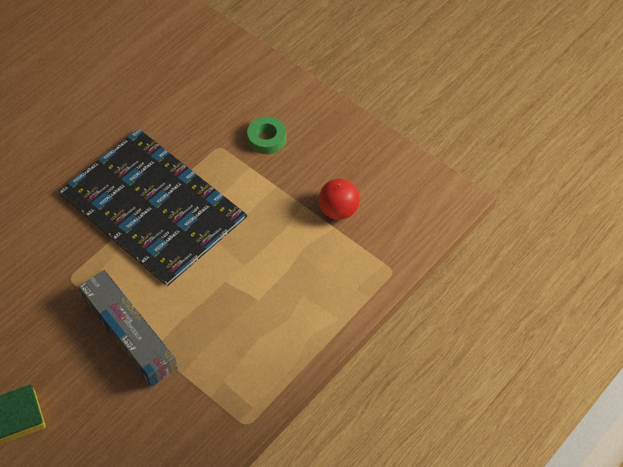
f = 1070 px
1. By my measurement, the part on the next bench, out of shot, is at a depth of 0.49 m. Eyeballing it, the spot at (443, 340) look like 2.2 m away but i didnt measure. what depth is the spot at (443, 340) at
2.44 m.
